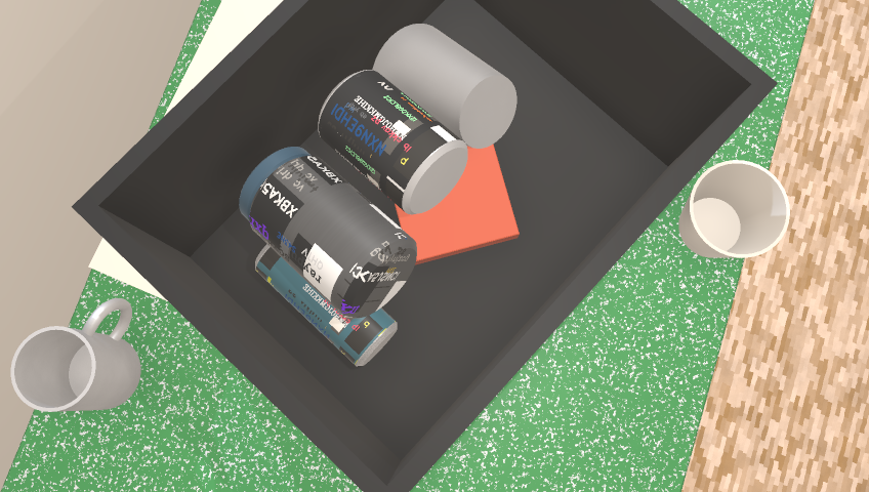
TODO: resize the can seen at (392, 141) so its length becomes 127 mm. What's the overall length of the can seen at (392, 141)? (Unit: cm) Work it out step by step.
Depth ≈ 68.7 cm
Opposite edges: (334, 89), (450, 190)
Size in the image = √((450 - 334)² + (190 - 89)²) = 154 px
Focal length ≈ 840 px
True size = depth · size in the image / focal length = 68.7 · 154 / 840 = 12.6 cm
